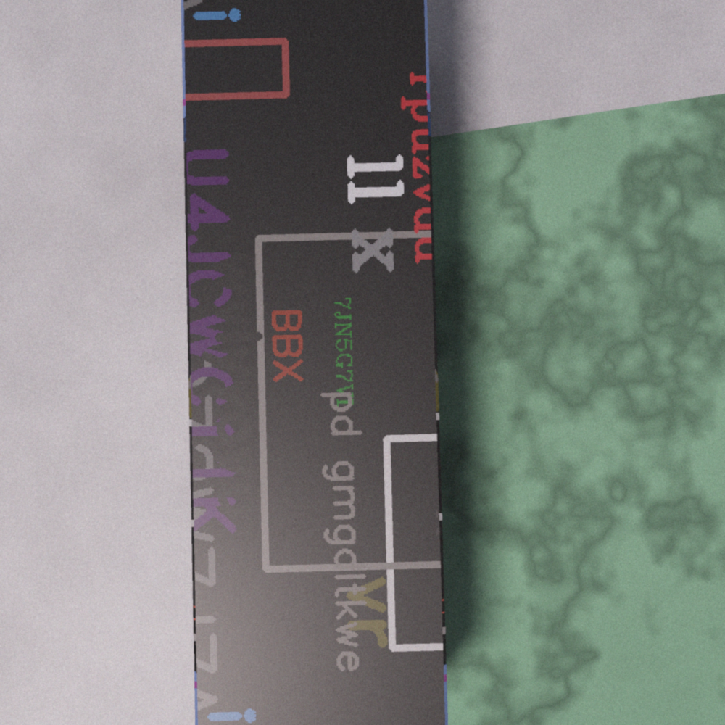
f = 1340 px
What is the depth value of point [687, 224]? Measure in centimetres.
About 42.3 cm.
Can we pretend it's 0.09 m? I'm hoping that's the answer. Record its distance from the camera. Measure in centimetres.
About 42.3 cm.
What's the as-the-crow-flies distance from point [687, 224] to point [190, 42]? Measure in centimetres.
About 16.9 cm.
